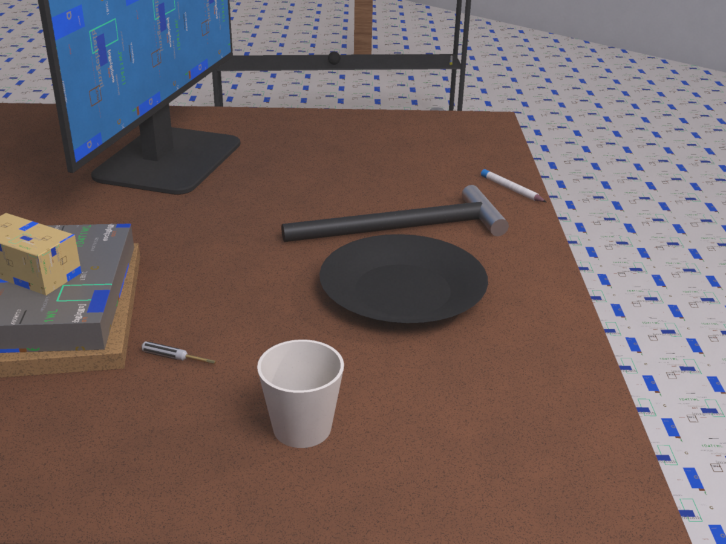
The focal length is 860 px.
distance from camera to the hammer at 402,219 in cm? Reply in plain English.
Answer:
The range from the camera to the hammer at 402,219 is 119 centimeters.
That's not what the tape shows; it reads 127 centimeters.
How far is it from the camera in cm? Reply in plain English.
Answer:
Seen from the camera, the hammer at 402,219 lies at a depth of 127 centimeters.
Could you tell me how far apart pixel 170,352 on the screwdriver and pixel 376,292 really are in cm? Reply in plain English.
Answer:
Measured point to point, pixel 170,352 on the screwdriver and pixel 376,292 are 28 centimeters apart.
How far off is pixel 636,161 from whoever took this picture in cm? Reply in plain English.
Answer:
The camera depth at pixel 636,161 is 327 centimeters.
